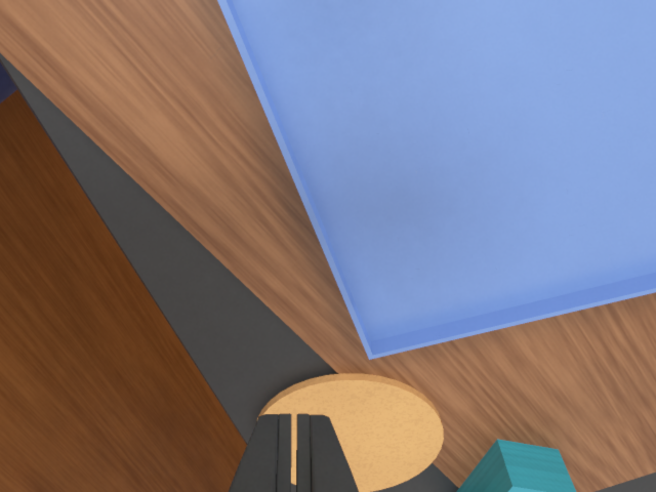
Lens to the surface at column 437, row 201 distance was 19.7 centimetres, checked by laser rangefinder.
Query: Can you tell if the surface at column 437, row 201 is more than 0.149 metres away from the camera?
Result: Yes.
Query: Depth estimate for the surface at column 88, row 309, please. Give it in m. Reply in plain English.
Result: The camera is 0.744 metres from the surface at column 88, row 309.
